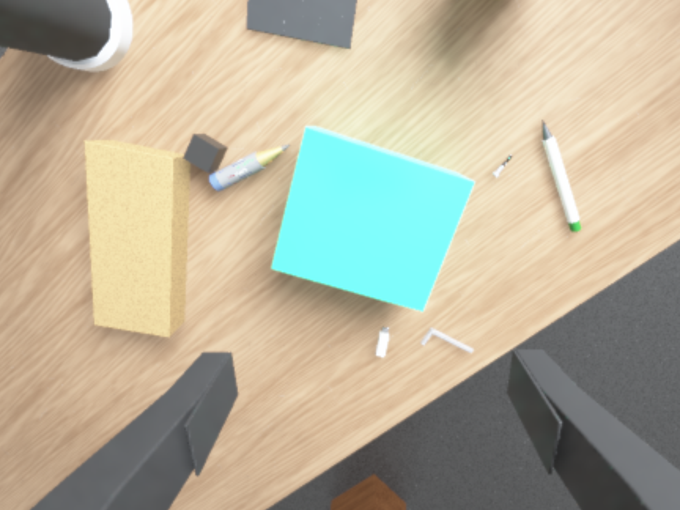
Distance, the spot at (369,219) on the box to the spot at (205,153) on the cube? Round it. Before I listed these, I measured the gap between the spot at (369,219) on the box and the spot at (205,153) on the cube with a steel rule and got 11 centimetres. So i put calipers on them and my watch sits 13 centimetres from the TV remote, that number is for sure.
11 centimetres
